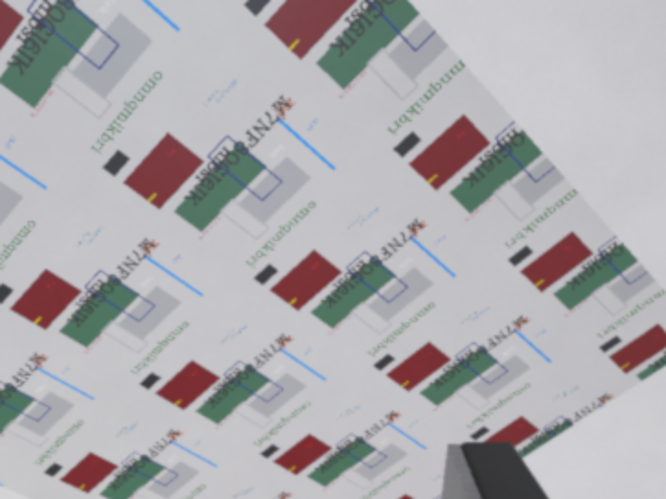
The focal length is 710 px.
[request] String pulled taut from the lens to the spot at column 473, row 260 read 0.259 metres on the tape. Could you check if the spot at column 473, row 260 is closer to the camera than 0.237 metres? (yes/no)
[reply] No.
